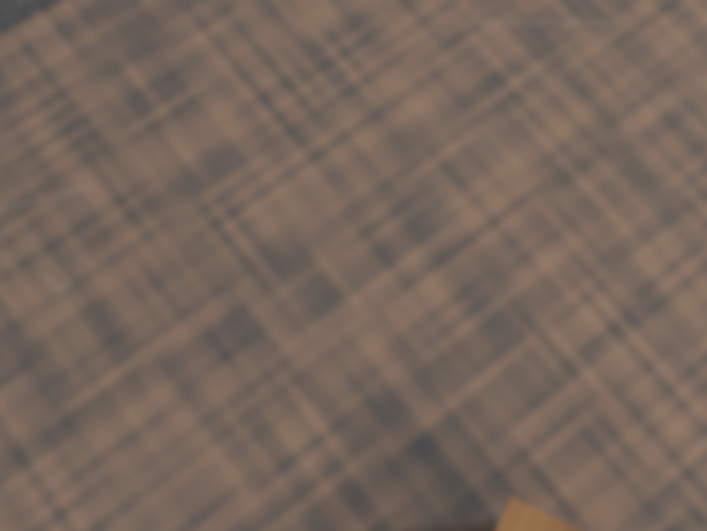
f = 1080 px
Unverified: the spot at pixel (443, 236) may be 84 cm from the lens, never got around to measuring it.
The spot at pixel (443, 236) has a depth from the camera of 25 cm.
